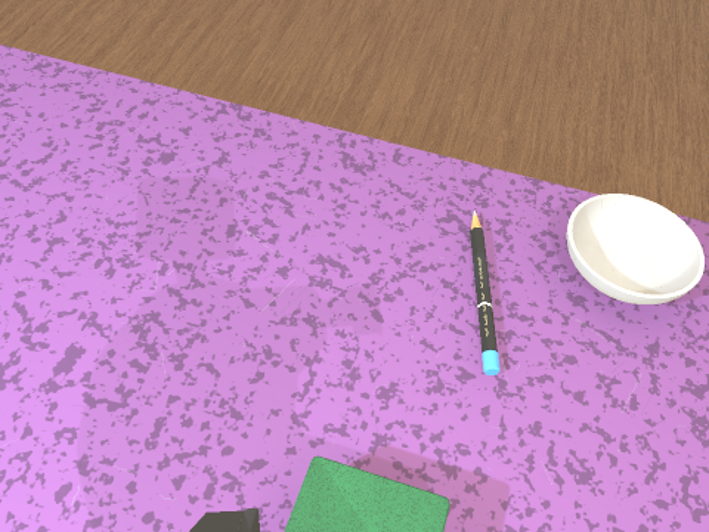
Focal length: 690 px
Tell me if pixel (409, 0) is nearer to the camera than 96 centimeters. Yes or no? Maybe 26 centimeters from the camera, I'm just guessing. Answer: no
